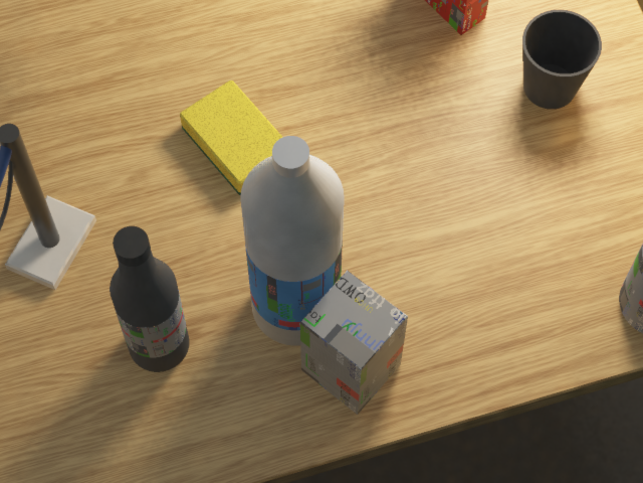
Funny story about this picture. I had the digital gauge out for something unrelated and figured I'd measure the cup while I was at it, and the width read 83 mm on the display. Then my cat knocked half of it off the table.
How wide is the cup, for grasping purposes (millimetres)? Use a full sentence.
Edge to edge, the cup spans 83 mm.
